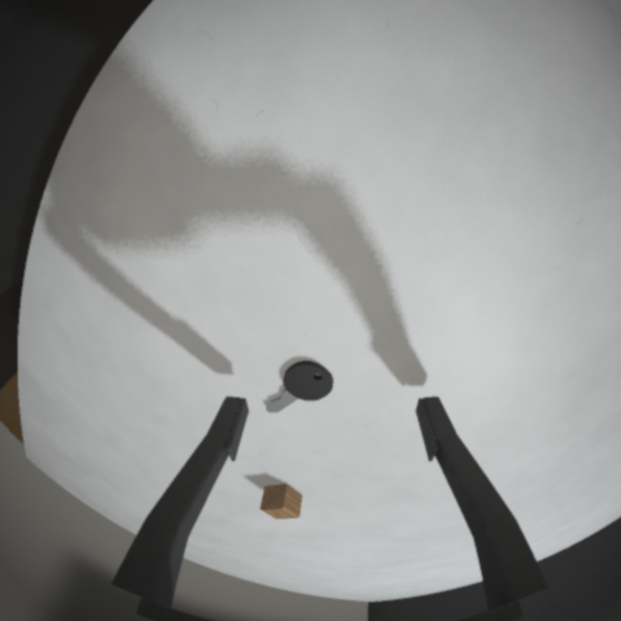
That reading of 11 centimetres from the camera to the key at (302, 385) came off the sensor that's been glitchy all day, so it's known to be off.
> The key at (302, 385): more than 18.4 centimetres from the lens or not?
No
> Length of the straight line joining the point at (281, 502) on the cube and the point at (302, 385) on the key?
About 11 centimetres, straight-line.
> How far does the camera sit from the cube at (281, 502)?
The camera is 18 centimetres from the cube at (281, 502).
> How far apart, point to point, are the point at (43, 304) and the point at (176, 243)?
It's about 12.3 centimetres.
